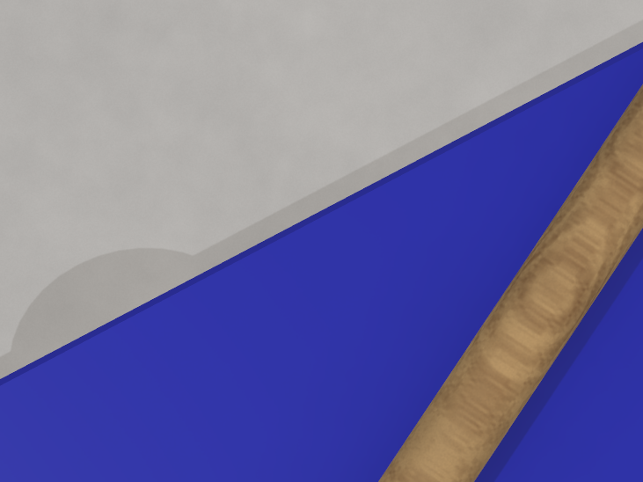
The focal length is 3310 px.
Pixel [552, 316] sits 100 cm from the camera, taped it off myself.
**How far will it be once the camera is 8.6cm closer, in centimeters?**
91.4cm.

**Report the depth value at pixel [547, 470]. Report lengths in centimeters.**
102.3cm.

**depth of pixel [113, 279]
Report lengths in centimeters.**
164.7cm.

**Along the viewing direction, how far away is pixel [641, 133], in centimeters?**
100.2cm.

